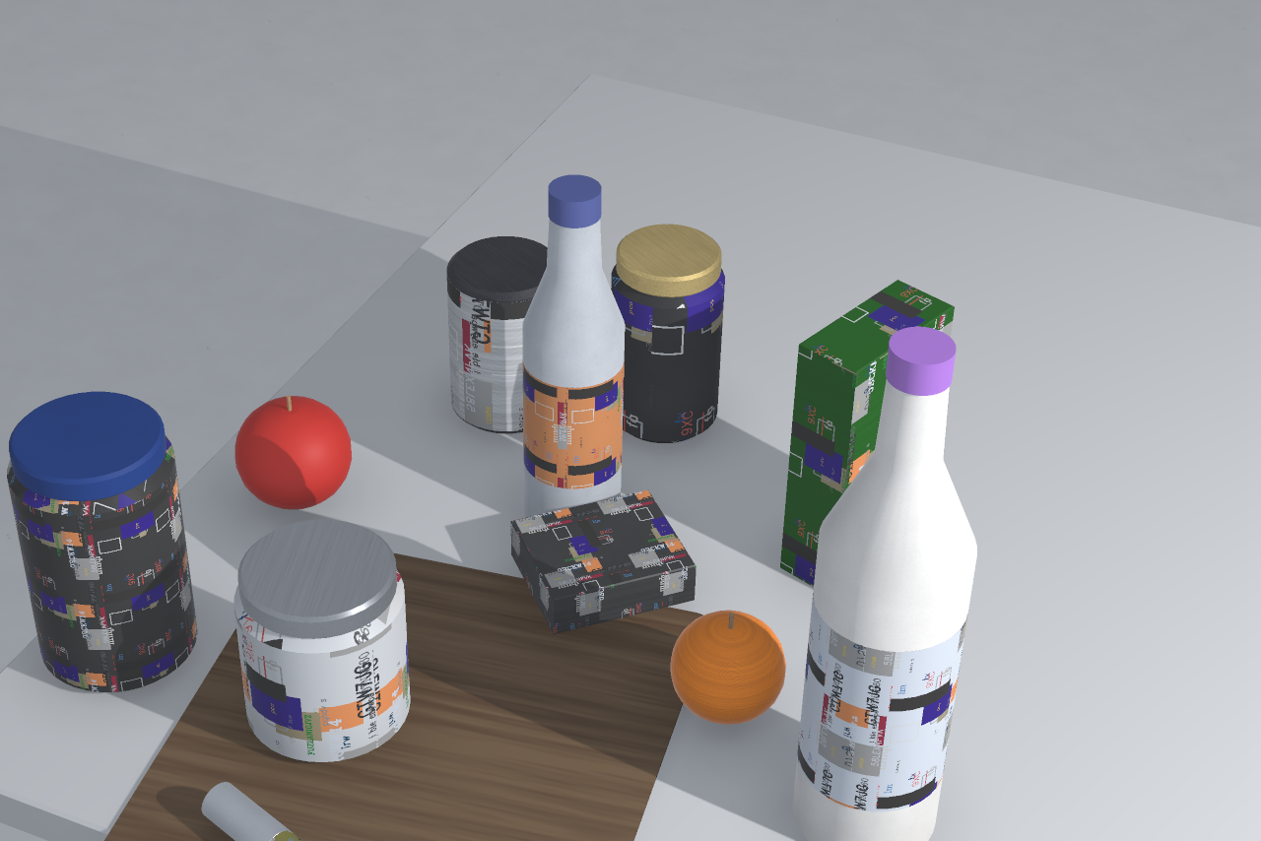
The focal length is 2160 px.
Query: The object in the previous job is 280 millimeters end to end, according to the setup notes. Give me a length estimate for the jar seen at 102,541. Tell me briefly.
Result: Probably 167 millimeters.
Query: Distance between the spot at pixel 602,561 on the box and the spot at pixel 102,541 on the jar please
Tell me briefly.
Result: Straight line: 290 millimeters.
